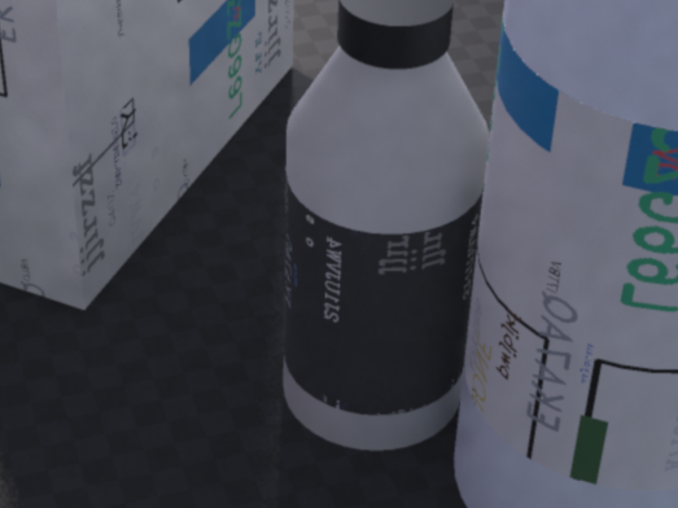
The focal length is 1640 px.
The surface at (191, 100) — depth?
57.3 centimetres
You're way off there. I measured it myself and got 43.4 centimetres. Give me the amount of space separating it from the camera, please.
43.4 centimetres
